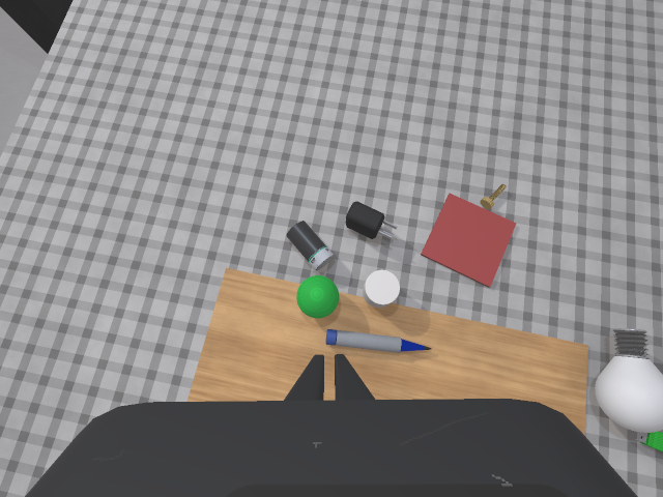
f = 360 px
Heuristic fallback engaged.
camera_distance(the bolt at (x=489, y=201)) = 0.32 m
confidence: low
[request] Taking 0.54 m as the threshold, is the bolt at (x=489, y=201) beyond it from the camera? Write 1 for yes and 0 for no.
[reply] 0
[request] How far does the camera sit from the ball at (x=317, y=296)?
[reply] 0.34 m
